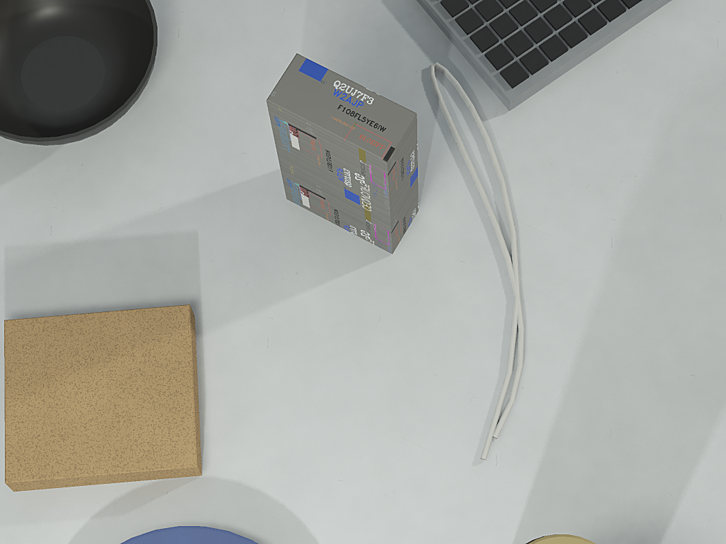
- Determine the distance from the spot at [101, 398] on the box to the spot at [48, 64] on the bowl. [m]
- 0.285 m
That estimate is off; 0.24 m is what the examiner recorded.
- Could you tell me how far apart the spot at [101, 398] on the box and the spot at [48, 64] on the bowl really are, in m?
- 0.24 m
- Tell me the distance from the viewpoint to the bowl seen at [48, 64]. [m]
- 1.129 m
